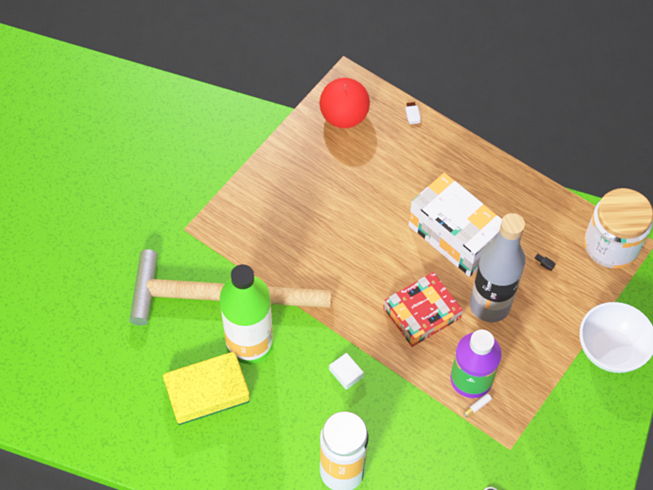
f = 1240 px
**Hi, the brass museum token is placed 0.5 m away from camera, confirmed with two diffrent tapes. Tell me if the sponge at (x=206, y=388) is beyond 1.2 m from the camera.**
yes

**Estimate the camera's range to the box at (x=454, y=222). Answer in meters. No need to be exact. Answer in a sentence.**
The box at (x=454, y=222) sits about 1.8 m away.

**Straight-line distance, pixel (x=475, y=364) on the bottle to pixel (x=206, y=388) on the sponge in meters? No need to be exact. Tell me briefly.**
0.4 m

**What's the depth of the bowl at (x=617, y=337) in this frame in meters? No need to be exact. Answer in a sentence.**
The depth is 1.8 m.

